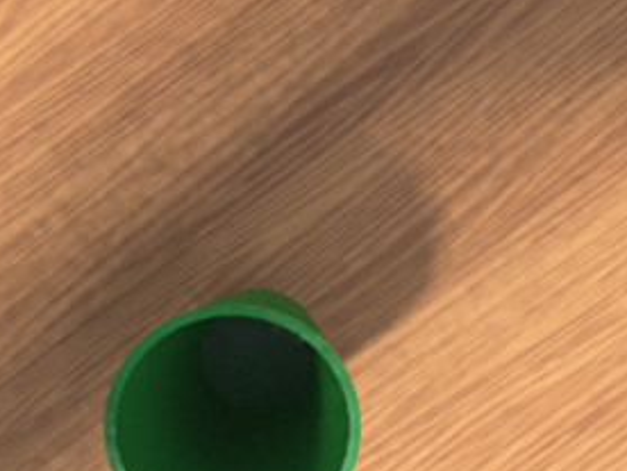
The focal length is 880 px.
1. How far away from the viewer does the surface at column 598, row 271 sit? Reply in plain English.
It's about 31.7cm away.
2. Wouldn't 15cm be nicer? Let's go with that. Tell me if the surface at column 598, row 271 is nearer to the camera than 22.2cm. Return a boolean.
False
